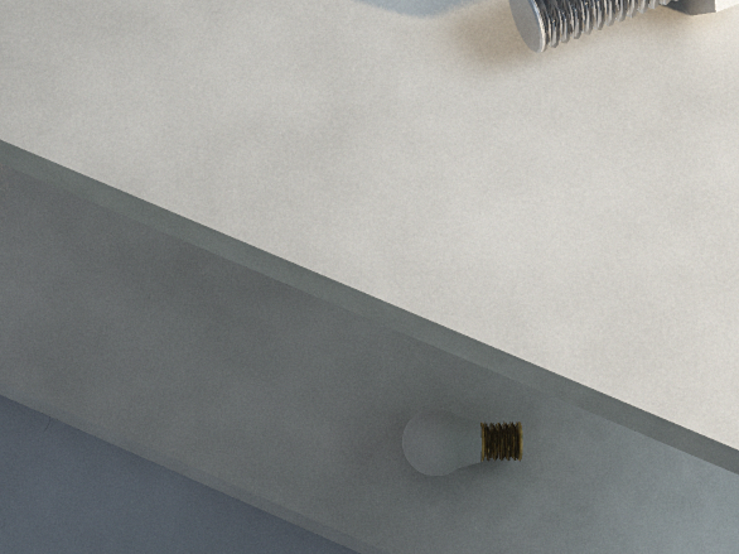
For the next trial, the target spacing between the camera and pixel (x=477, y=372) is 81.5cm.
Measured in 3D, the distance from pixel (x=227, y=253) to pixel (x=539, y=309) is 8.1cm.
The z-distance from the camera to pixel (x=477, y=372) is 73.4cm.
